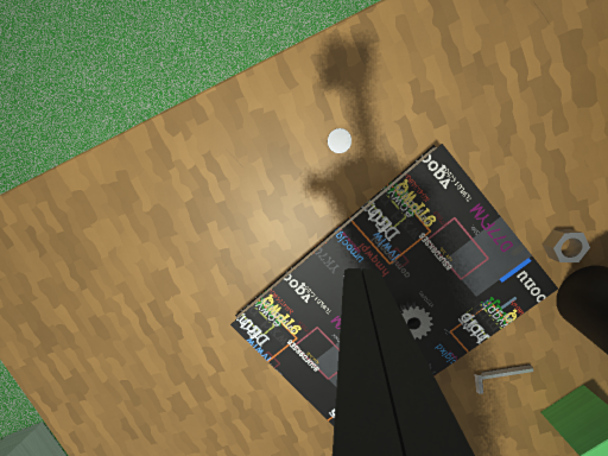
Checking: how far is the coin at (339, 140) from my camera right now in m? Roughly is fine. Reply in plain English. Maybe 0.26 metres.
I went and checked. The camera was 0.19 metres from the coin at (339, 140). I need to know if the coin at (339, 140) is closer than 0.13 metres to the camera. no
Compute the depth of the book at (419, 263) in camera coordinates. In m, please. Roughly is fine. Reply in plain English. The camera is 0.19 metres from the book at (419, 263).
